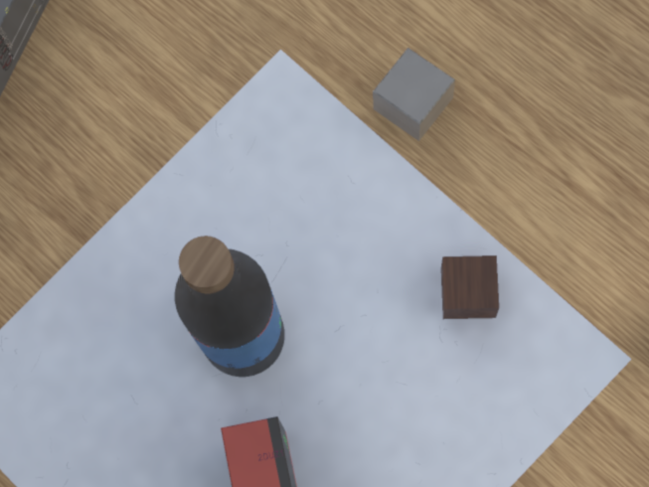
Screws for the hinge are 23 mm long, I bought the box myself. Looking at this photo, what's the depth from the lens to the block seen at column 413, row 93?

1085 mm

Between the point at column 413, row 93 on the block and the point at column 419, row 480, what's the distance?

267 mm

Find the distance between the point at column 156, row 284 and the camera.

1101 mm

